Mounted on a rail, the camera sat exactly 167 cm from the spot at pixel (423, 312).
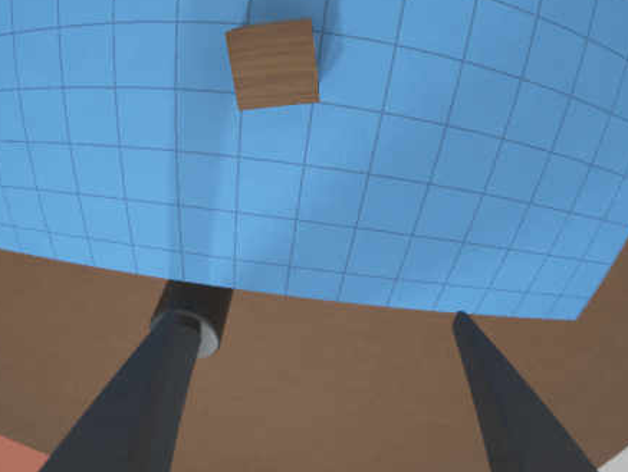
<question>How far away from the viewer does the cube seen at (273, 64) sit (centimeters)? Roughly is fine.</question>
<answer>23</answer>
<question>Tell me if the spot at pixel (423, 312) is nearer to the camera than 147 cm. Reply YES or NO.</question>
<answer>NO</answer>
